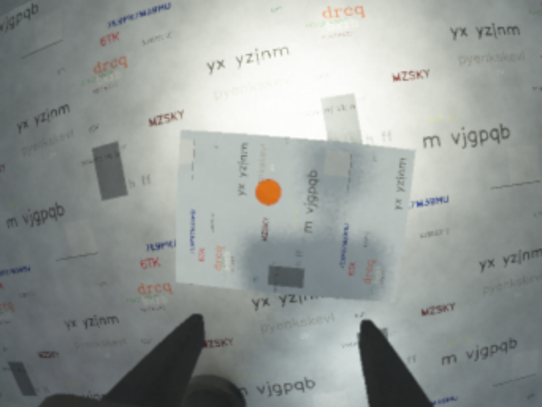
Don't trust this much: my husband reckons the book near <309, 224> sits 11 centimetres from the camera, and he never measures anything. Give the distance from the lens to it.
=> 39 centimetres
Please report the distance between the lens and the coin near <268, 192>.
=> 38.8 centimetres
